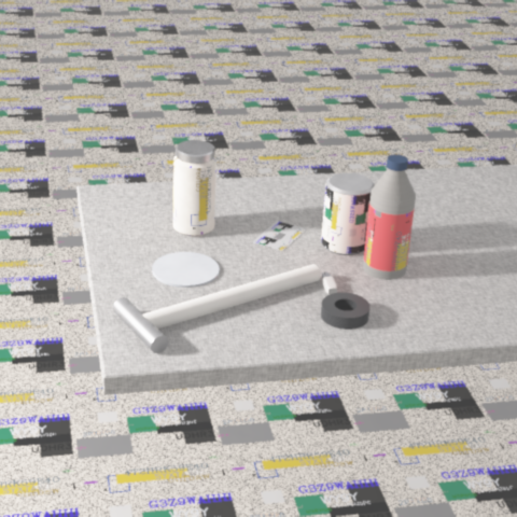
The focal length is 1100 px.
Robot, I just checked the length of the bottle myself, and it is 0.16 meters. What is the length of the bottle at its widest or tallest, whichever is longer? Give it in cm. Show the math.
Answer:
Actual size ≈ 16.0 cm (from the question)
So the length is 16.0 cm.
